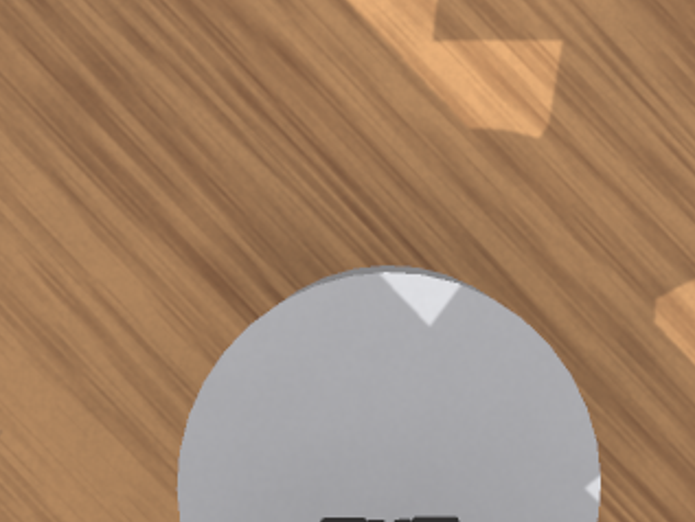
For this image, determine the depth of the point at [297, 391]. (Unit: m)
0.11
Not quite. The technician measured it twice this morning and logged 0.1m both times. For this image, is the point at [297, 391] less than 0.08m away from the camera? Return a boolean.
False
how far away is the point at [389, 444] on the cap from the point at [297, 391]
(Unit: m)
0.01
